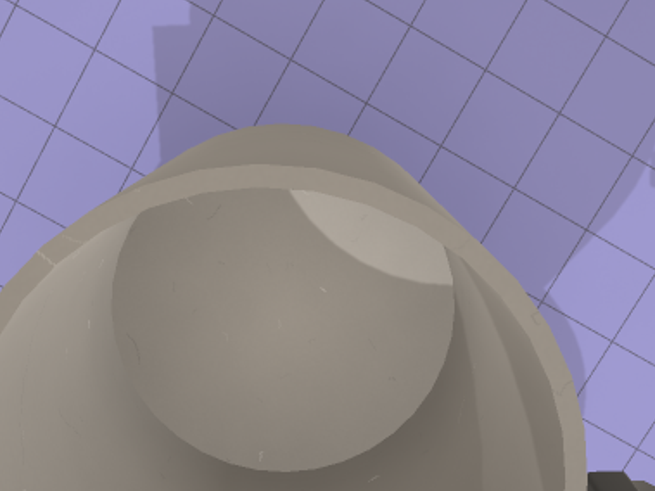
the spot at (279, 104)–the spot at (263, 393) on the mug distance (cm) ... 7
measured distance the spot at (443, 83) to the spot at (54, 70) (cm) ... 9
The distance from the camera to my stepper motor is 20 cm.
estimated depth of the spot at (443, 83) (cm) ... 23
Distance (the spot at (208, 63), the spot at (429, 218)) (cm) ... 11
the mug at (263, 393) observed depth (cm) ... 23
